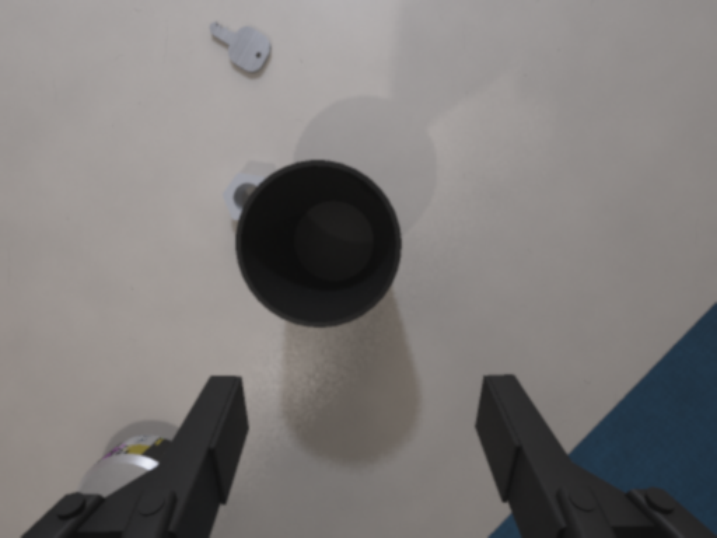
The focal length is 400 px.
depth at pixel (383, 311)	11.5 inches
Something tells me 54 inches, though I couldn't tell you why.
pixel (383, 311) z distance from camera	11.5 inches
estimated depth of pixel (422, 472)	12 inches
